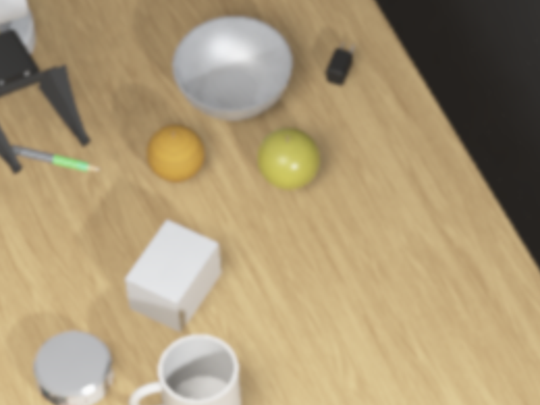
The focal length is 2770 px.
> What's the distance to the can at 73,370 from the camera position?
3.03 meters
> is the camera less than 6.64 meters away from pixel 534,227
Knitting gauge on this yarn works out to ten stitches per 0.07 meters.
yes
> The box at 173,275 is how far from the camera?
3.06 meters
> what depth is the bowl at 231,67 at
3.29 meters
